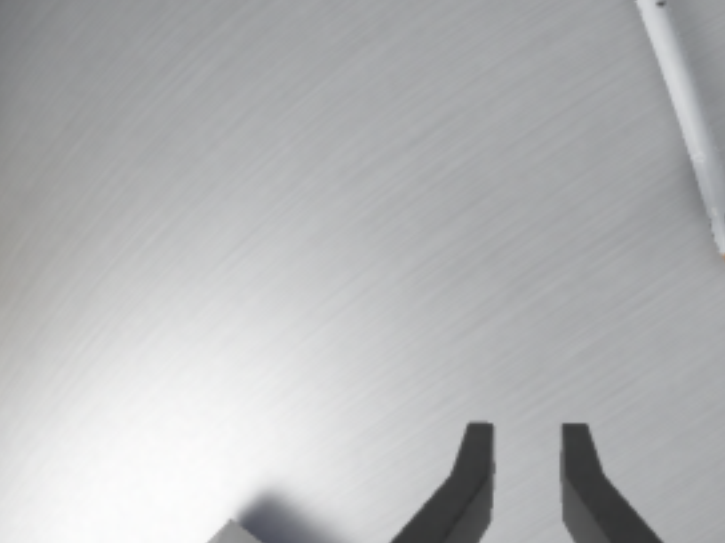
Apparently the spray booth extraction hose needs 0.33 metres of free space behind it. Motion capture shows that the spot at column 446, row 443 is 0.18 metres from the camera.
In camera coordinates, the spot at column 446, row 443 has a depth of 0.18 metres.
